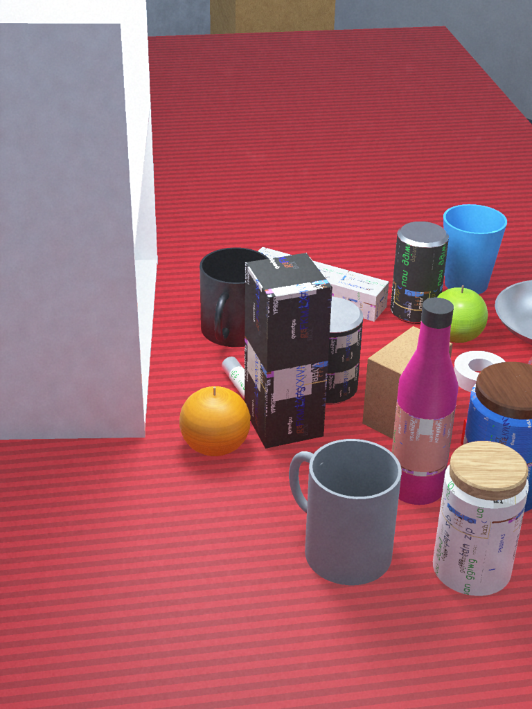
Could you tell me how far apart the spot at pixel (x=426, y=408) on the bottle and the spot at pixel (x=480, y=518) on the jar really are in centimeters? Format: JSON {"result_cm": 14}
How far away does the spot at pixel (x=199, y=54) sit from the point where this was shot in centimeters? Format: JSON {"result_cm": 230.8}
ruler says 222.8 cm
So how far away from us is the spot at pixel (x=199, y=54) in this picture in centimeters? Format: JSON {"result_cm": 222.8}
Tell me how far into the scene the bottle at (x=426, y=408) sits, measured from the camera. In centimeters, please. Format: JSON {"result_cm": 106.9}
